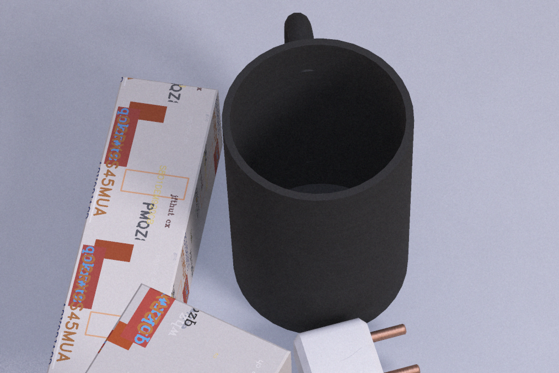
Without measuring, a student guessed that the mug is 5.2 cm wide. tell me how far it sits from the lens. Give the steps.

Real size ≈ 7.1 cm
Endpoints: (226, 178), (411, 163)
Apparent size = √((411 − 226)² + (178 − 163)²) = 186 px
Focal length ≈ 2480 px
Distance = focal length × real size ÷ apparent size = 2480 × 7.1 ÷ 186 = 94.7 cm
